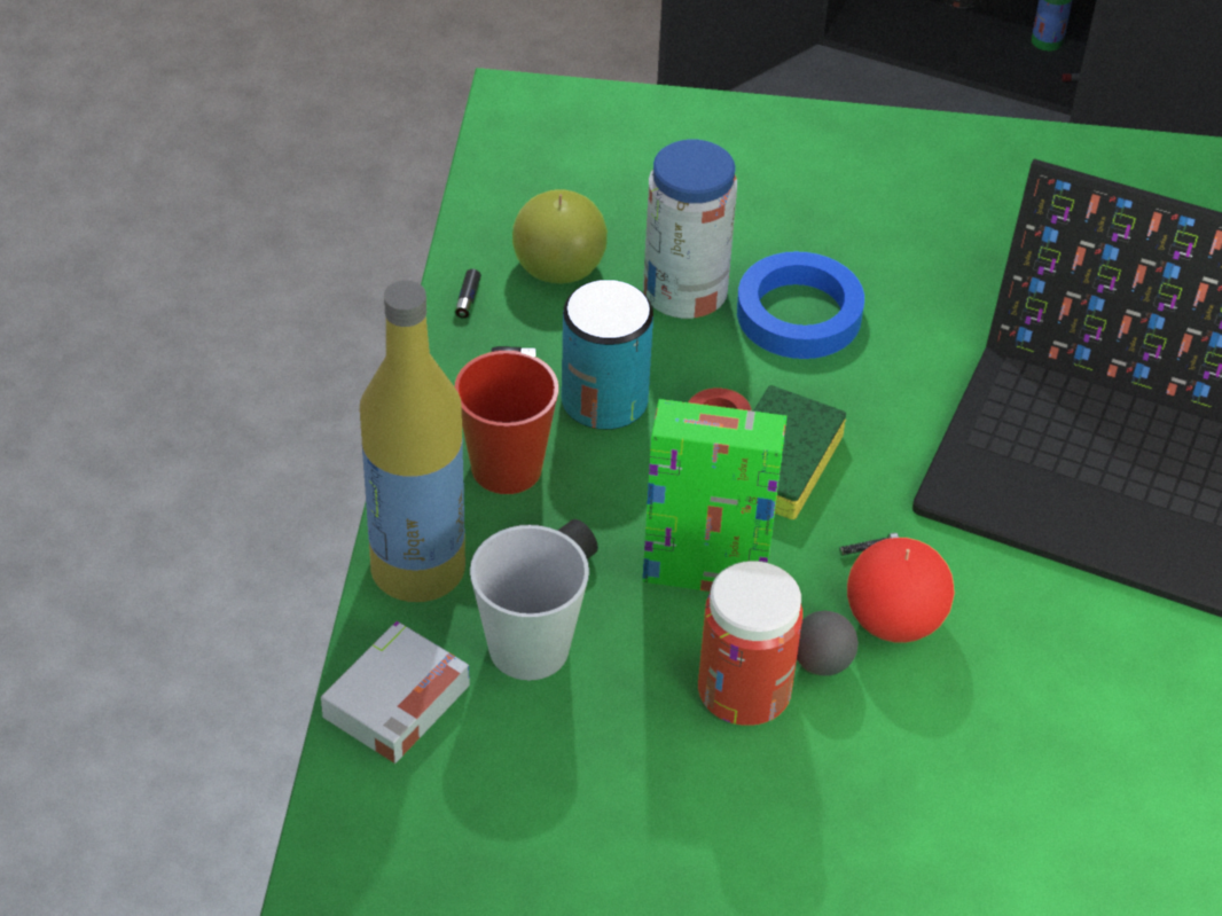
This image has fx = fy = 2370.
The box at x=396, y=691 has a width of 0.1 m.
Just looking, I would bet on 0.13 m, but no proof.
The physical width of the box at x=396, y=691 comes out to 0.1 m.
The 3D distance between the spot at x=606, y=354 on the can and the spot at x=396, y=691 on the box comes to 0.34 m.
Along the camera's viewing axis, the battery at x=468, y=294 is 2.09 m out.
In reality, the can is 0.07 m wide.
